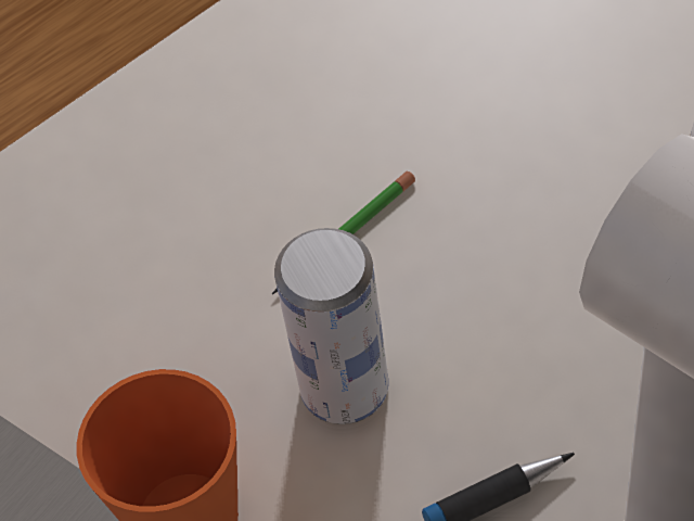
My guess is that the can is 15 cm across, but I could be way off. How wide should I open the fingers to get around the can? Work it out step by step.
Depth ≈ 95.8 cm
Edge pixels: (287, 335), (379, 317)
Size in pixels = √((379 - 287)² + (335 - 317)²) = 94 px
Focal length ≈ 1750 px
True size = depth × size in pixels / focal length = 95.8 × 94 / 1750 = 5.1 cm
